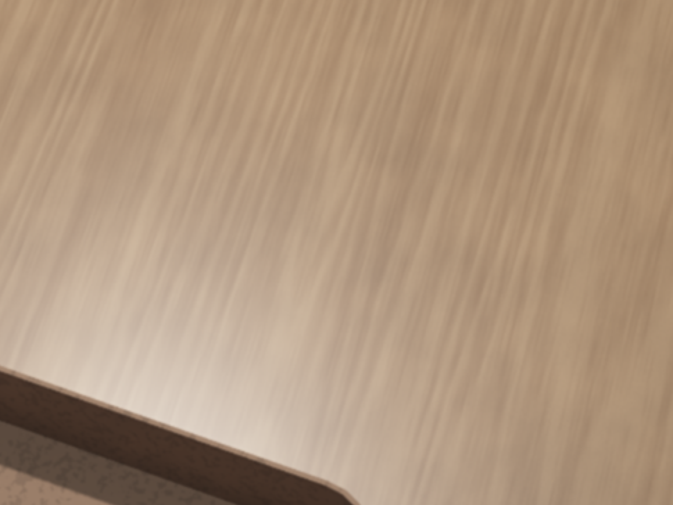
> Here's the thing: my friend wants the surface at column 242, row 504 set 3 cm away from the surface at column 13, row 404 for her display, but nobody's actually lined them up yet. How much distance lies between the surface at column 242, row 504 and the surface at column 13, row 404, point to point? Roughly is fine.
Approx. 10 cm
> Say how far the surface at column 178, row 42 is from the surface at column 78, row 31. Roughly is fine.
Approx. 4 cm
